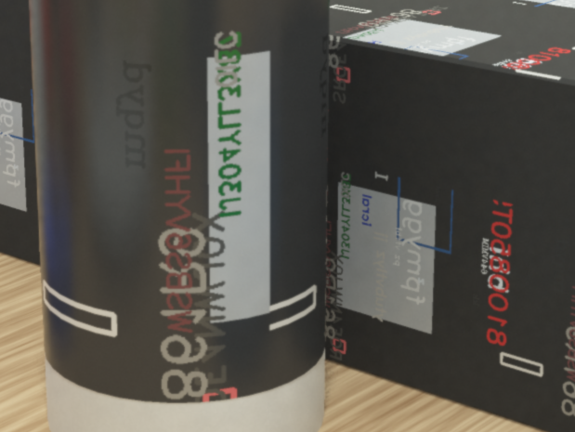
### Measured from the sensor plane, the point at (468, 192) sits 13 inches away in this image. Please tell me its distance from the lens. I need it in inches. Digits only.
13

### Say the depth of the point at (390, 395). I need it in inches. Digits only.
14

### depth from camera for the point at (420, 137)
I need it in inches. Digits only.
13

